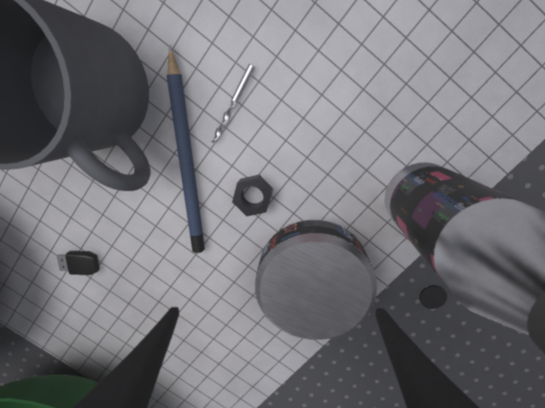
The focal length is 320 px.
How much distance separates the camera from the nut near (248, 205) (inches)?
Around 9.2 inches.
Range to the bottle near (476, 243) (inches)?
Around 4.9 inches.
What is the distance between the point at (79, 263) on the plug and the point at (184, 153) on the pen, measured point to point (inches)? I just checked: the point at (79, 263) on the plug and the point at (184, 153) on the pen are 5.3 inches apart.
5.3 inches.
